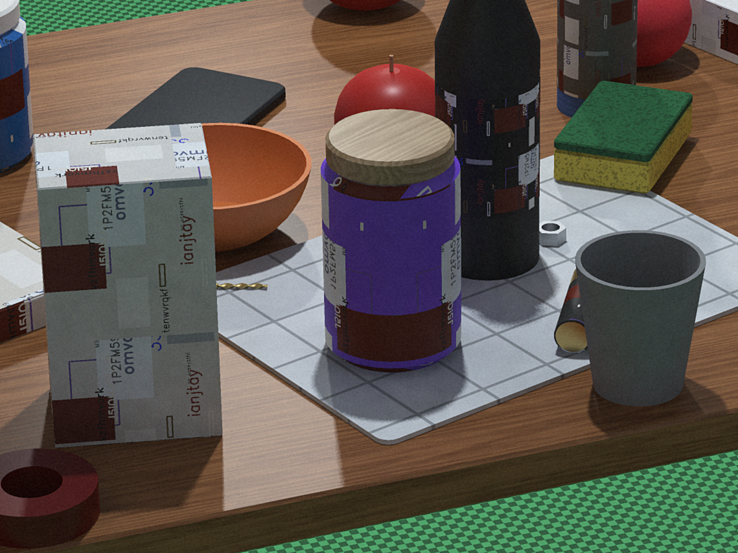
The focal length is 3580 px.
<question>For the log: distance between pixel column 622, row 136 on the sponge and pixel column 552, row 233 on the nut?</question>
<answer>0.1 m</answer>
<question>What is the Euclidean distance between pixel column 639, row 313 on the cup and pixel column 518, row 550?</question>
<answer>1.61 m</answer>
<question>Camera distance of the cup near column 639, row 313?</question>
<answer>1.9 m</answer>
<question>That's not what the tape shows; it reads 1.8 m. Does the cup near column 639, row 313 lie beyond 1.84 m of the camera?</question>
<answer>Nope</answer>
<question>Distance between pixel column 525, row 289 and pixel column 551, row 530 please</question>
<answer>1.41 m</answer>
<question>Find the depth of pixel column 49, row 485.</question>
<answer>1.76 m</answer>
